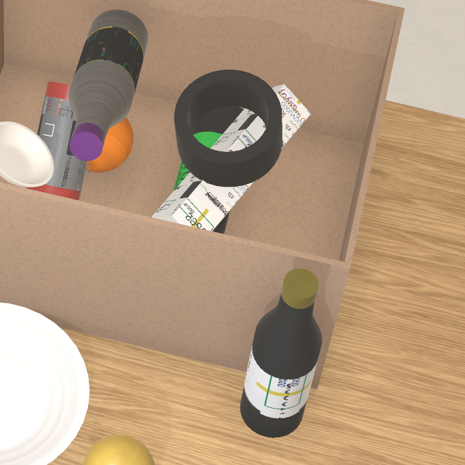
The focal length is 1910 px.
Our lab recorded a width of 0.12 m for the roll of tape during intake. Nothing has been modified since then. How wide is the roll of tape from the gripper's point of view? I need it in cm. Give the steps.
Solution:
Actual size ≈ 12.0 cm, as given
There's nothing to calculate: the width is 12.0 cm.
